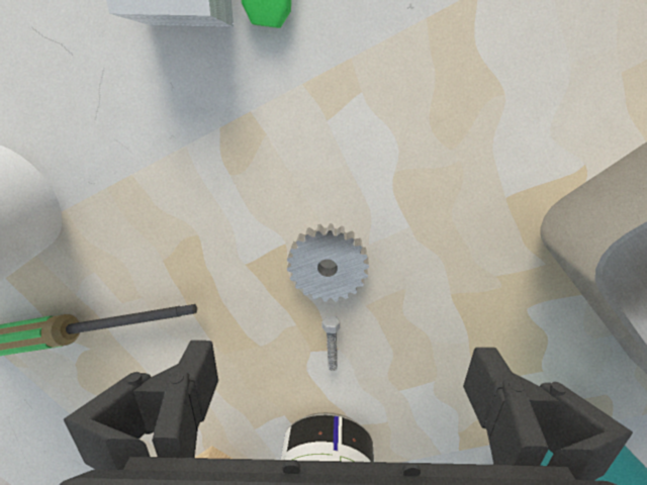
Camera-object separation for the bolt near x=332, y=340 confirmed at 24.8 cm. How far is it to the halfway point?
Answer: 12.4 cm
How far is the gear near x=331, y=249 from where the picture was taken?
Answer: 21.1 cm
